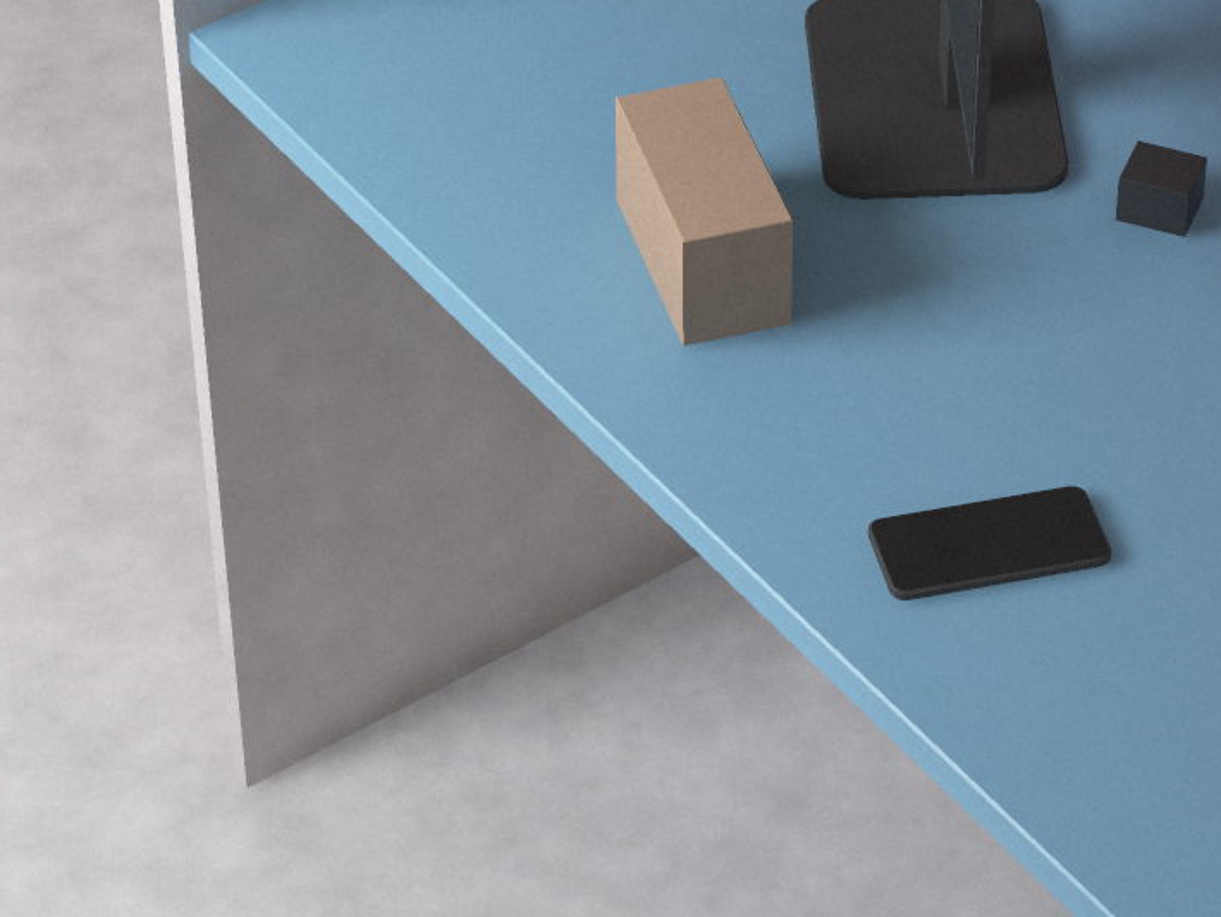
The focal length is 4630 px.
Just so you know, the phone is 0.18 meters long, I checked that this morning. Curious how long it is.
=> 0.18 meters
